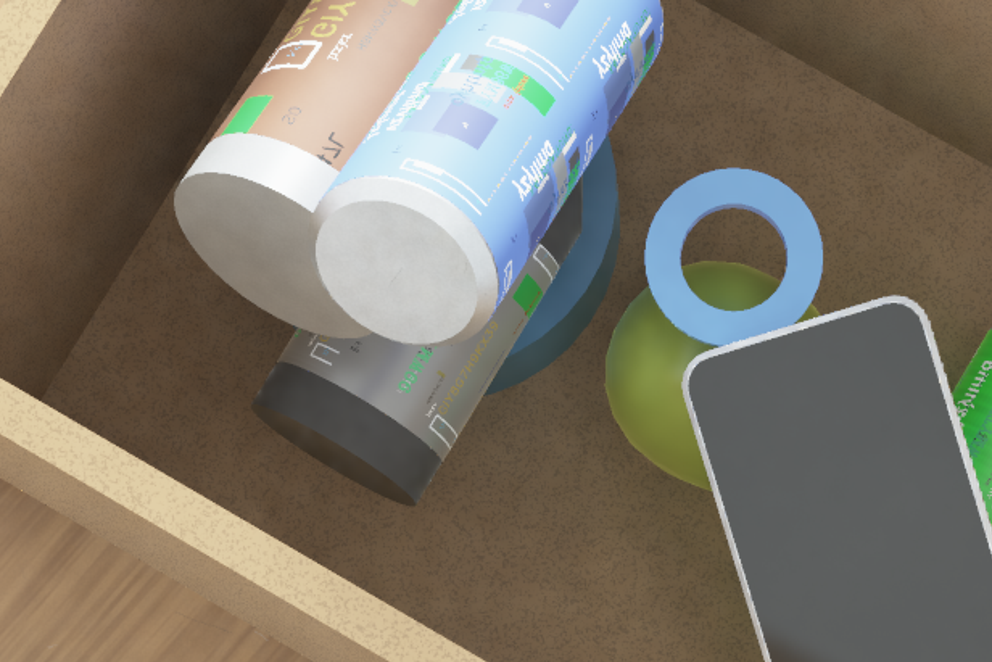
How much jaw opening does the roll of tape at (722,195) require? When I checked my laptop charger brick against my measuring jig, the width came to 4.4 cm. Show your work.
Depth ≈ 115.0 cm
Edges: (647, 279), (817, 228)
Size in the image = sqrt((817 - 647)^2 + (279 - 228)^2) = 177 px
Focal length ≈ 3880 px
True size = depth * size in the image / focal length = 115.0 * 177 / 3880 = 5.2 cm
